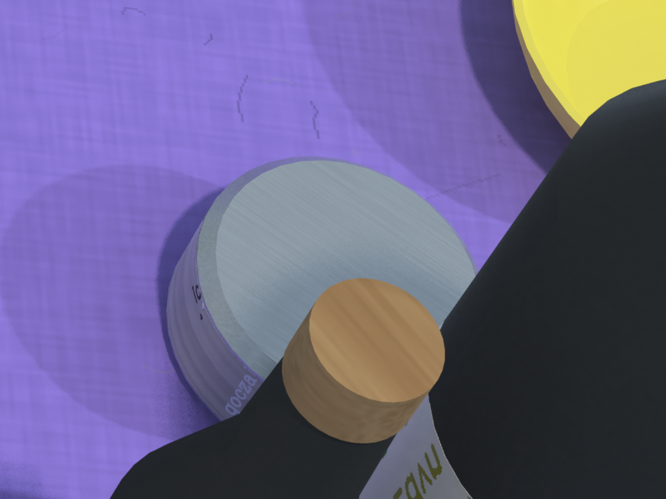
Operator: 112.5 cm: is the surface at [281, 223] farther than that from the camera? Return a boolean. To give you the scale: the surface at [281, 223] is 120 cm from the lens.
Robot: true
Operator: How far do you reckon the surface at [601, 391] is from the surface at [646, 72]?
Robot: 40.3 cm
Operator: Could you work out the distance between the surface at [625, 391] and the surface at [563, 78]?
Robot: 38.8 cm
